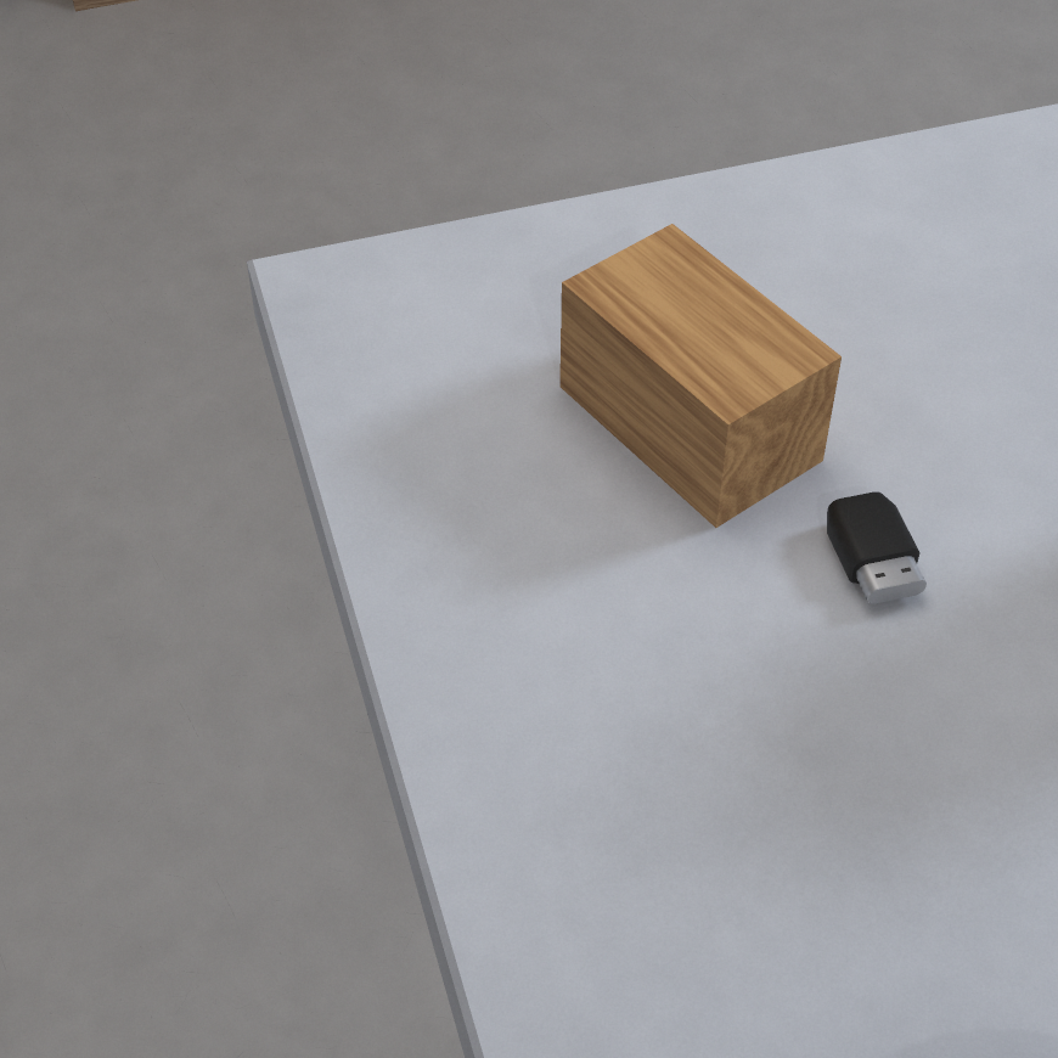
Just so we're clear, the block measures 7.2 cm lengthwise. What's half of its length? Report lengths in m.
0.036 meters
